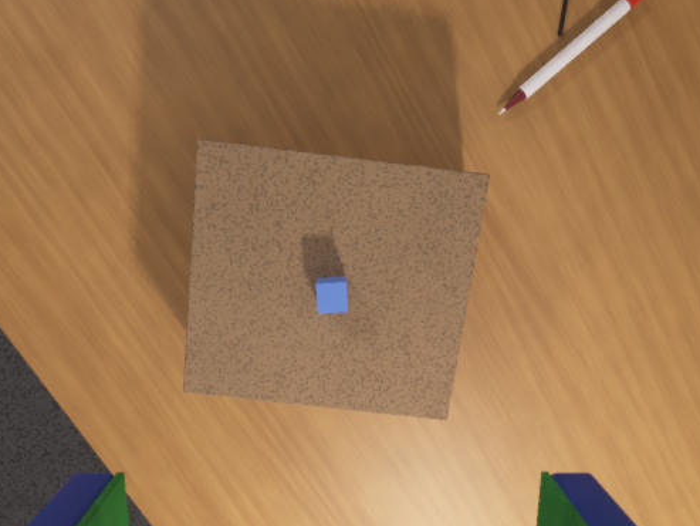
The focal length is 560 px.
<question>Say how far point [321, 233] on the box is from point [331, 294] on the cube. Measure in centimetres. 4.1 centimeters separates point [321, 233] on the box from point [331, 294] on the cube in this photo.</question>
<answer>4.1</answer>
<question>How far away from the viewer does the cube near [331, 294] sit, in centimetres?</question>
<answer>34.6</answer>
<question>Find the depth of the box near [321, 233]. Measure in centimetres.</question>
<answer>35.9</answer>
